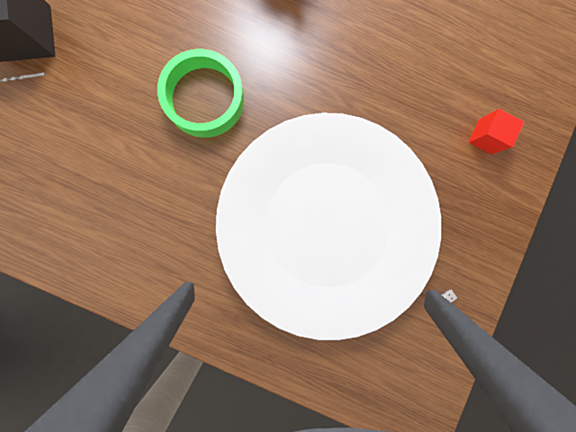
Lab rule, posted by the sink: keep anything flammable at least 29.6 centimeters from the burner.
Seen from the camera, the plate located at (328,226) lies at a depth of 34.7 centimeters.
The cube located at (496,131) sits 33.3 centimeters from the camera.
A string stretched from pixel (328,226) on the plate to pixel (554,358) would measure 138.1 centimeters.
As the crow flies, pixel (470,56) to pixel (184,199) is 39 centimeters.
